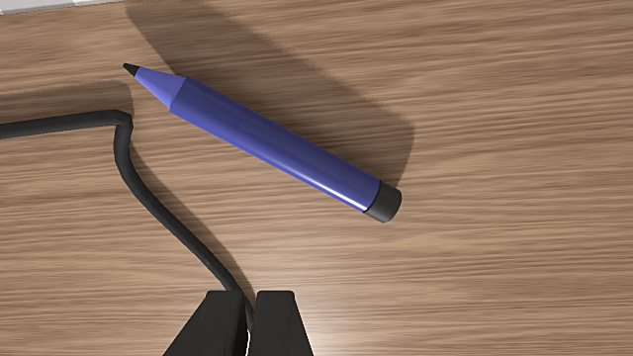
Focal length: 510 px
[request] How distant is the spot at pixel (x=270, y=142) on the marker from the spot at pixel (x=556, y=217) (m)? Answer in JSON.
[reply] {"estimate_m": 0.121}
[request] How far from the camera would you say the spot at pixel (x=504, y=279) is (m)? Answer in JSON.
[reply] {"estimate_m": 0.229}
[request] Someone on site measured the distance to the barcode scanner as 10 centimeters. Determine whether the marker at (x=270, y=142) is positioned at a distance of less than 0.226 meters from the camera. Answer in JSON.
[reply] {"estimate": true}
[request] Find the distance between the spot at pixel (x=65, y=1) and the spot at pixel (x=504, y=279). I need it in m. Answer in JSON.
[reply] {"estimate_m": 0.208}
